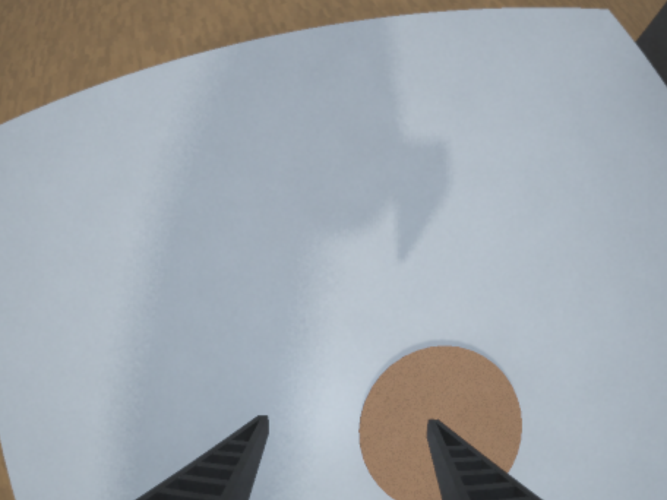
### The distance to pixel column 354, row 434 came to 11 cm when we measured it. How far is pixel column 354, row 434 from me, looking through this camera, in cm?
11 cm

